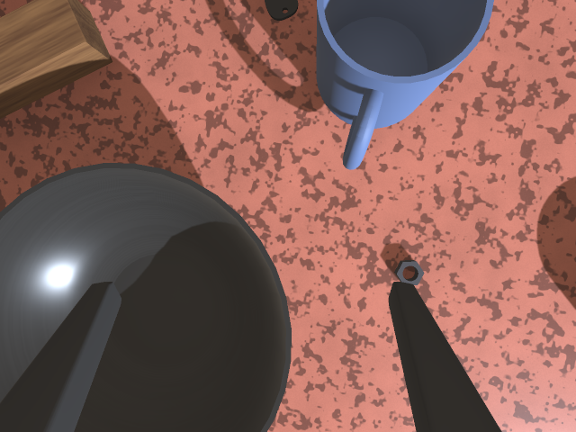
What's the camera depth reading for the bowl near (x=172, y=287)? I'd say 281 millimeters.
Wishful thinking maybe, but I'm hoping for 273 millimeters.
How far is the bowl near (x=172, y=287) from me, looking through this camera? The camera is 281 millimeters from the bowl near (x=172, y=287).
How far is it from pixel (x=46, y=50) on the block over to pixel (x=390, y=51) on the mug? Roughly 228 millimeters.
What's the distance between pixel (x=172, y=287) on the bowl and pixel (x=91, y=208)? They're about 77 millimeters apart.
